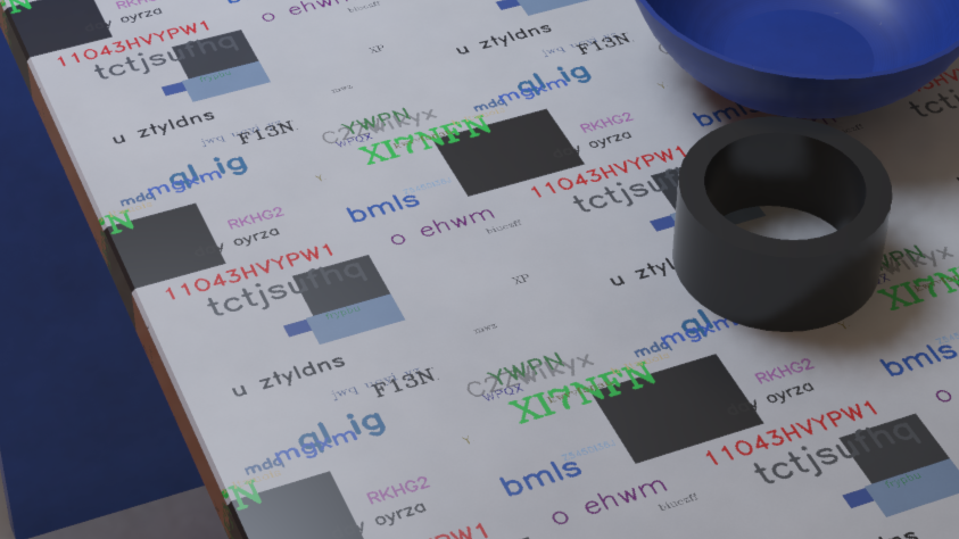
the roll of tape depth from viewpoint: 113 centimeters
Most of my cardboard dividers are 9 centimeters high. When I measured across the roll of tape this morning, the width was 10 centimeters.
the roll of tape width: 10 centimeters
